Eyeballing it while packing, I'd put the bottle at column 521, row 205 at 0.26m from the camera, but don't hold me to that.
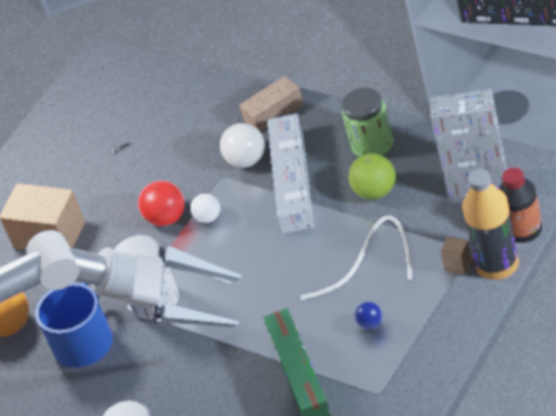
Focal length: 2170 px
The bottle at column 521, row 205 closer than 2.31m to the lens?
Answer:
no
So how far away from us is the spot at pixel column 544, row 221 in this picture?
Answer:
3.13m
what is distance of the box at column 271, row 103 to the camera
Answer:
3.36m
